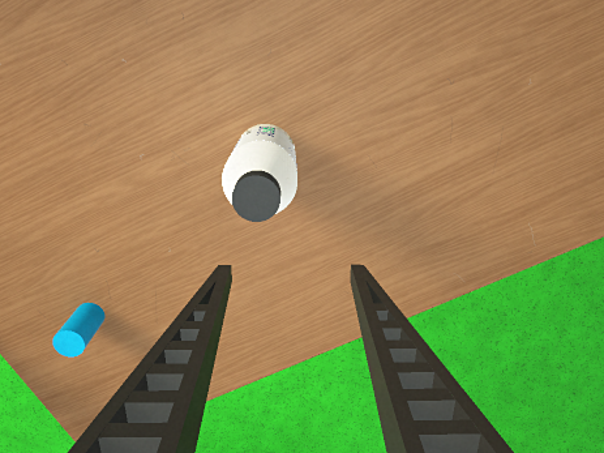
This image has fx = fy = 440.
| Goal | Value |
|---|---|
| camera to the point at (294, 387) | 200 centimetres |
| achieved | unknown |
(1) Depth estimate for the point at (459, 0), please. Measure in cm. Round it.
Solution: 35 centimetres.
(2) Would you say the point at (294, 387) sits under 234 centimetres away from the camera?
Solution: Yep.
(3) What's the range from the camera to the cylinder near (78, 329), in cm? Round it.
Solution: 40 centimetres.
